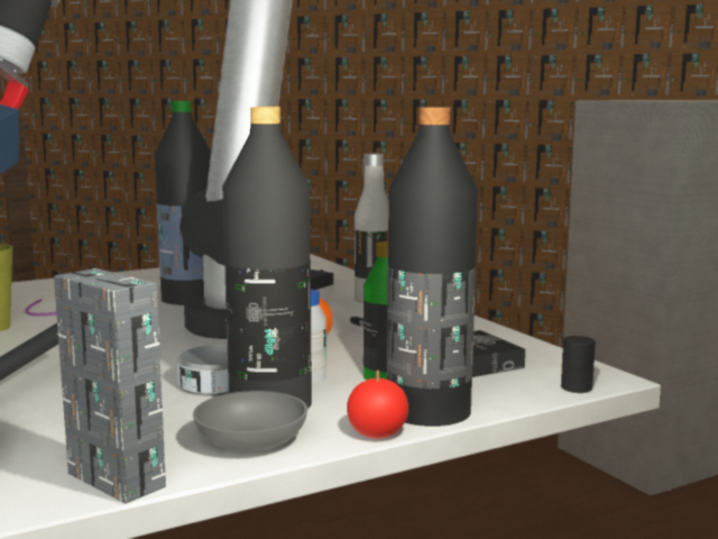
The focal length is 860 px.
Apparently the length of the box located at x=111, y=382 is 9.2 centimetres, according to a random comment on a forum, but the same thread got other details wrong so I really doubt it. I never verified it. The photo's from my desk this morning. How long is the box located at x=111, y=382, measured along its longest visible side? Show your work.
Distance from the camera ≈ 70.5 cm
Opposite edges: (104, 270), (116, 498)
Span in the image = √((116 - 104)² + (498 - 270)²) = 228 px
Actual span = distance from the camera × span in the image / focal length = 70.5 × 228 / 860 = 18.7 cm
